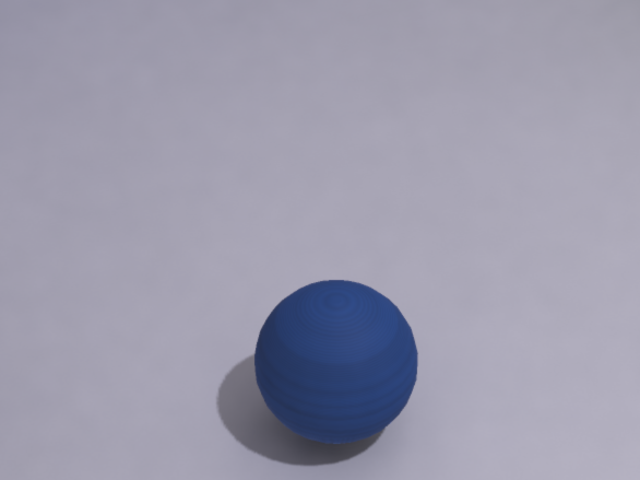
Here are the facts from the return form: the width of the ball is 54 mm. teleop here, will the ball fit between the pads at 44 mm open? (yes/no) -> no
